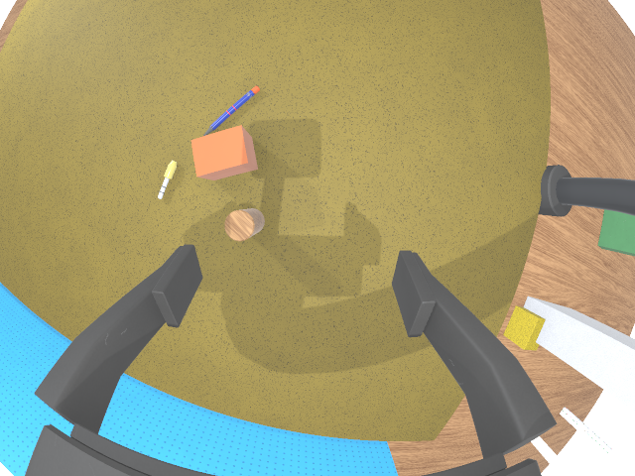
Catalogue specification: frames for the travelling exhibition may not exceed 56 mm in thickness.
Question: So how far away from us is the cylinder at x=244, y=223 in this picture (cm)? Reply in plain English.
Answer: Somewhere near 25.3 centimeters.

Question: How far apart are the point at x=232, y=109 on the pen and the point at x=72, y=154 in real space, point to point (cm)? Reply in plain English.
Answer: Approximately 30.2 centimeters.

